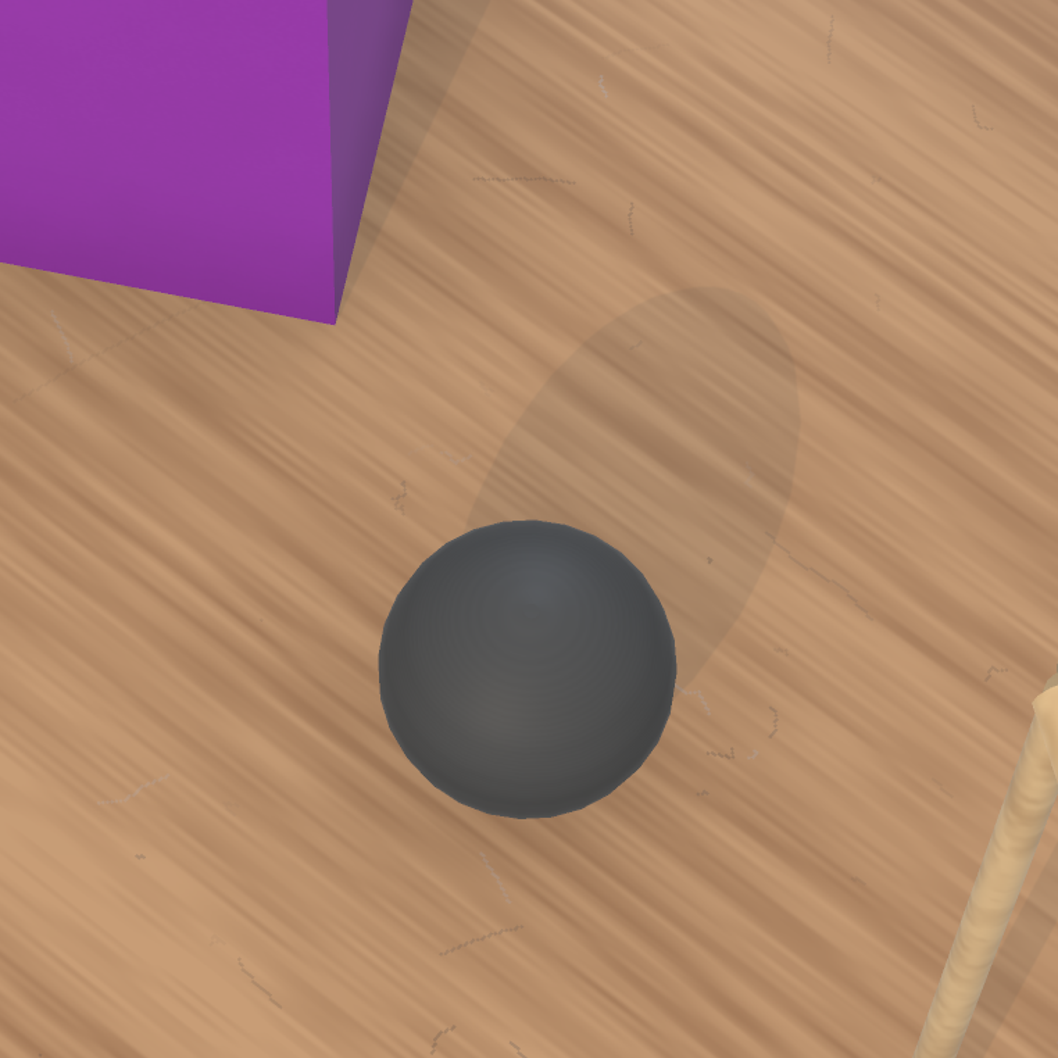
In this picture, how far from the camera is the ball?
roughly 58.3 cm
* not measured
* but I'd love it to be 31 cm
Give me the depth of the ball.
roughly 58.3 cm
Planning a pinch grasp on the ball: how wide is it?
roughly 3.9 cm
